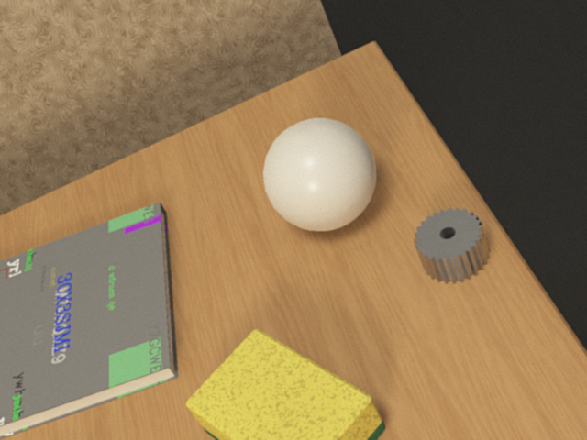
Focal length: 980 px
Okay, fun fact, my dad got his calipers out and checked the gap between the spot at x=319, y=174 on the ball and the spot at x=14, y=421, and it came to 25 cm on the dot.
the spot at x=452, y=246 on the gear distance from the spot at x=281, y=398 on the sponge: 14 cm
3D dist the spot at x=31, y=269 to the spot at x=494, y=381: 36 cm
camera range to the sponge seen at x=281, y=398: 54 cm
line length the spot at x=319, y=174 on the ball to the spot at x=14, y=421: 25 cm
